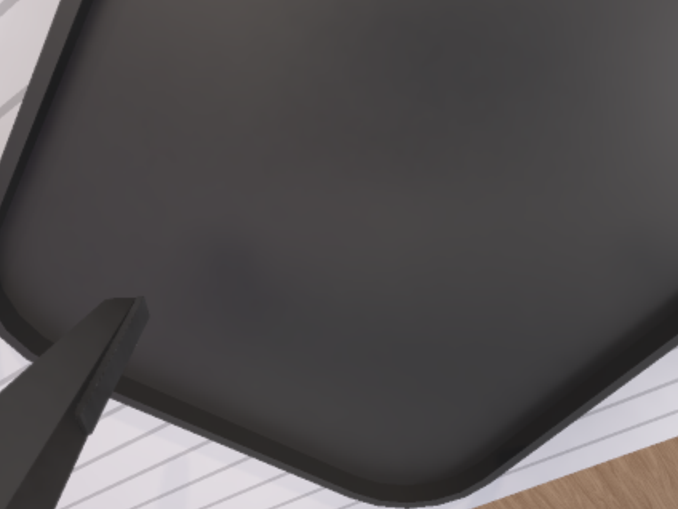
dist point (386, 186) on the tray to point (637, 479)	185.1 centimetres.
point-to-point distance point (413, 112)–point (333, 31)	2.8 centimetres.
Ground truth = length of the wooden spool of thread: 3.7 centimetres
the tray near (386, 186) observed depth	15.2 centimetres.
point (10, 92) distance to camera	14.4 centimetres.
